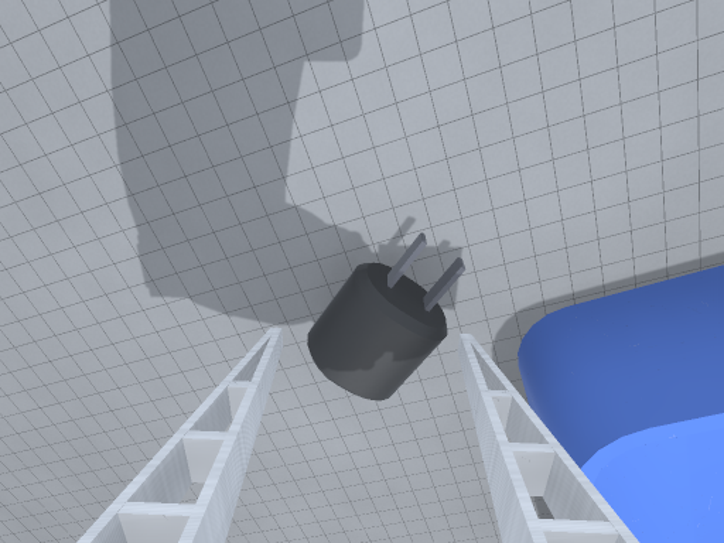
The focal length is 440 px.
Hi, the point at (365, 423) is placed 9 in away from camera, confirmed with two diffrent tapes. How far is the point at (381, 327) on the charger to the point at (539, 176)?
Approx. 3.3 in.
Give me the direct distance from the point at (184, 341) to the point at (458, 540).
Approx. 7.9 in.
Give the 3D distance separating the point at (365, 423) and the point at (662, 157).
Approx. 6.9 in.
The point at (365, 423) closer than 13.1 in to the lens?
Yes.
